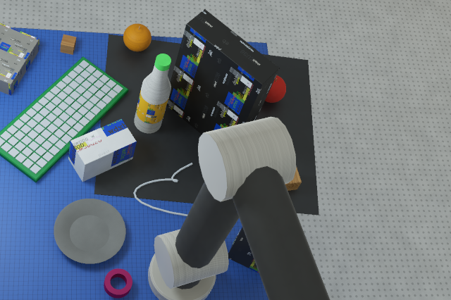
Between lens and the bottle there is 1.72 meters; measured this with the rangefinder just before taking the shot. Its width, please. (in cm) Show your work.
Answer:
Distance from the camera: about 172.0 cm (given)
Opposite edges: (141, 90), (168, 96)
Apparent span = sqrt((168 - 141)^2 + (96 - 90)^2) = 28 px
Focal length: about 820 px
Physical span = distance from the camera * apparent span / focal length = 172.0 * 28 / 820 = 5.9 cm
